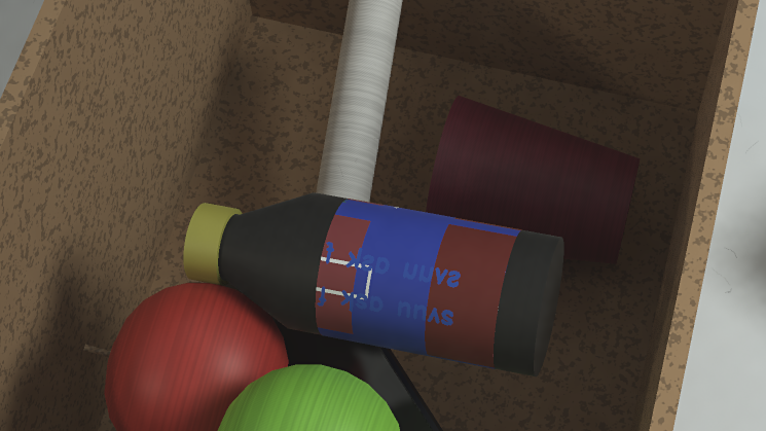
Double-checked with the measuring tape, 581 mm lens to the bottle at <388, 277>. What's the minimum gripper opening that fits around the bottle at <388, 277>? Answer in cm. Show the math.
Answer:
Depth: about 58.1 cm (your figure)
Opposite edges: (358, 341), (383, 205)
Size in pixels = sqrt((383 - 358)^2 + (341 - 205)^2) = 138 px
Focal length: about 1570 px
Actual size = depth * size in pixels / focal length = 58.1 * 138 / 1570 = 5.1 cm
